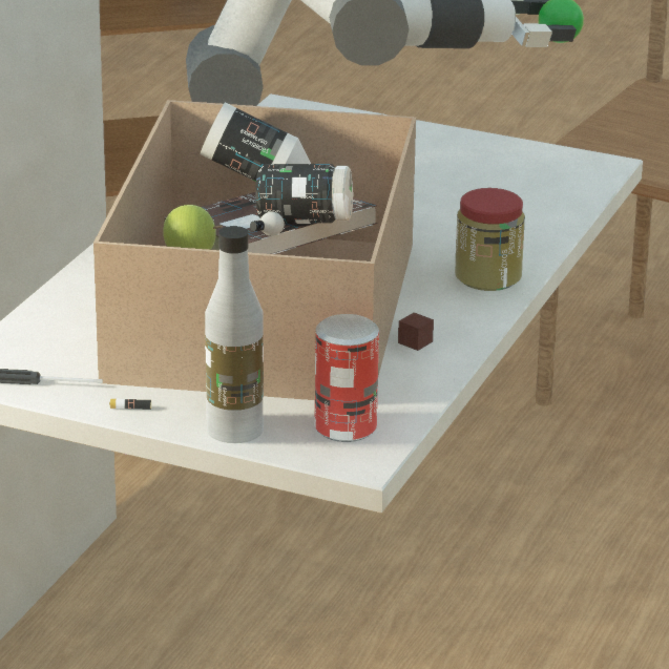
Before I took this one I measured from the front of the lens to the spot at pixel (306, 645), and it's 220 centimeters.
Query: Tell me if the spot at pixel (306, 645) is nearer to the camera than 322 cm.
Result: Yes.
